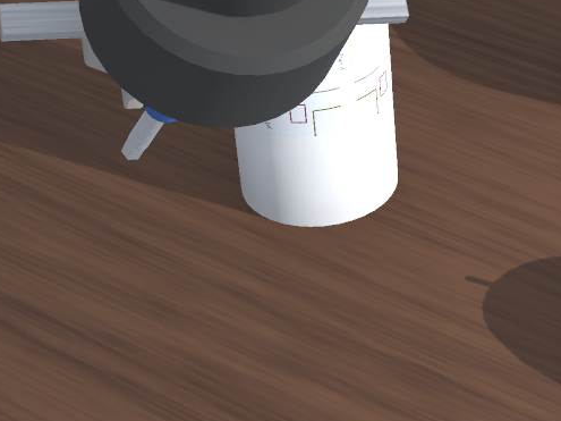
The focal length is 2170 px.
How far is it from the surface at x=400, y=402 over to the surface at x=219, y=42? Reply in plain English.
The segment joining the surface at x=400, y=402 and the surface at x=219, y=42 has a length of 162 millimetres.

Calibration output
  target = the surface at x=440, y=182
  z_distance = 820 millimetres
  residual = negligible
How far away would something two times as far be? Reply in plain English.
That would be 1640 millimetres.

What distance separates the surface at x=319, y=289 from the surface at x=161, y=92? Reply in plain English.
Going straight from the surface at x=319, y=289 to the surface at x=161, y=92 covers 154 millimetres.

